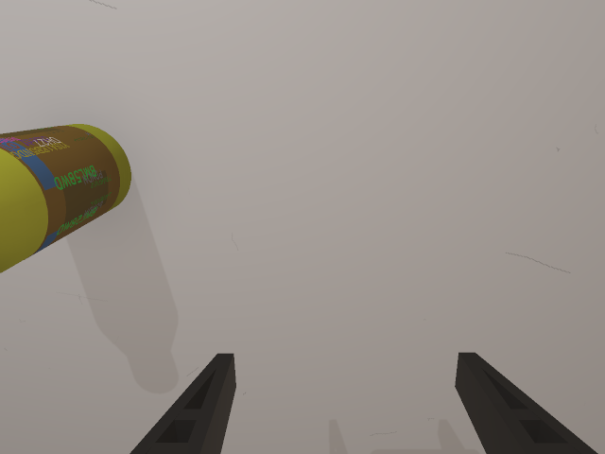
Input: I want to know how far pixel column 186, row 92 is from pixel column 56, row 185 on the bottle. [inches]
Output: 3.5 in
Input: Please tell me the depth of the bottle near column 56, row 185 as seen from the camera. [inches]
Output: 7.1 in
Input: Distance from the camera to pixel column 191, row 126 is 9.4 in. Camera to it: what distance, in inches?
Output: 9.4 in
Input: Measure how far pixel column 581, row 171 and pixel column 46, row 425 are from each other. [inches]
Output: 16.2 in
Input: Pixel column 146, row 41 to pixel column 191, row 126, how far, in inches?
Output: 2 in
